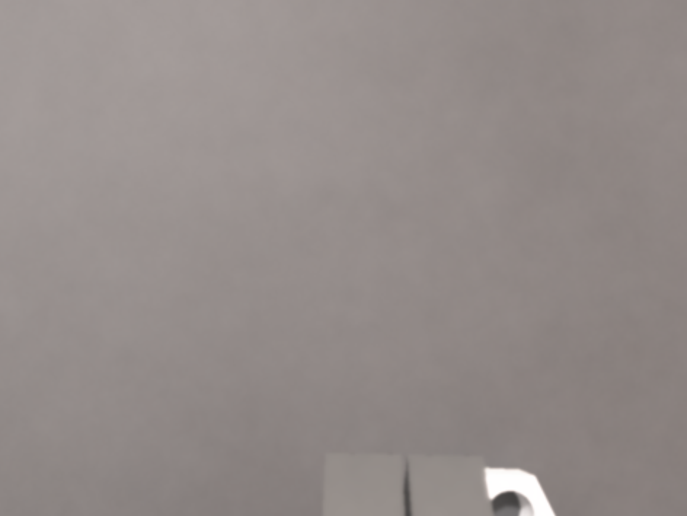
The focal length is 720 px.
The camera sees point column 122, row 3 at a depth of 6.1 inches.
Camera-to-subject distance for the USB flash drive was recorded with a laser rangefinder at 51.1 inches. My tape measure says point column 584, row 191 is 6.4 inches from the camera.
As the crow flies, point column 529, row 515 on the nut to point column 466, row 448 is 0.7 inches.
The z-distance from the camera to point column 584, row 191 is 6.4 inches.
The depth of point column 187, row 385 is 5.8 inches.
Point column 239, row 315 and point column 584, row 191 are 3.2 inches apart.
